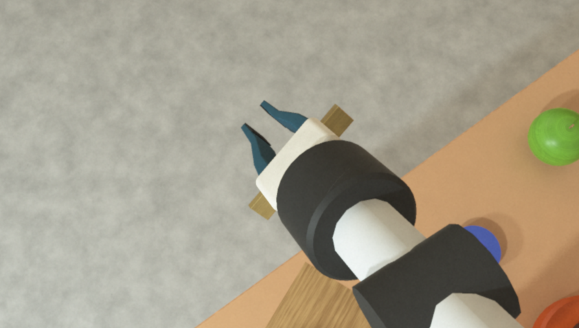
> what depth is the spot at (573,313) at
The scene depth at the spot at (573,313) is 73.6 cm.
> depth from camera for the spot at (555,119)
The z-distance from the camera to the spot at (555,119) is 77.2 cm.
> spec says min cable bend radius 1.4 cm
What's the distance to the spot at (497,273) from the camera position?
In camera coordinates, the spot at (497,273) has a depth of 27.7 cm.
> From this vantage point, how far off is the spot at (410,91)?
Relative to the camera, the spot at (410,91) sits at a depth of 177.8 cm.
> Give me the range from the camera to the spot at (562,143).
The depth of the spot at (562,143) is 76.5 cm.
